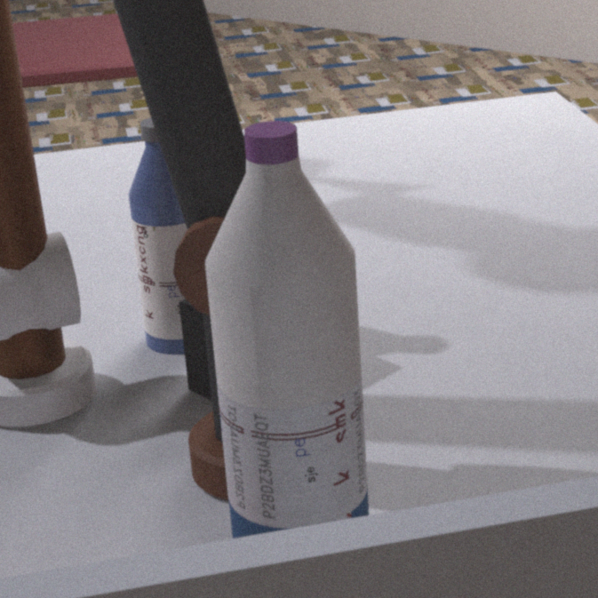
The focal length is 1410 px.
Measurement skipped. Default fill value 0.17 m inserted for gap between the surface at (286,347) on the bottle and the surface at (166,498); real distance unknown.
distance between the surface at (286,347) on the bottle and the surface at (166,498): 0.268 m
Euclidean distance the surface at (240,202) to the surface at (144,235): 0.405 m
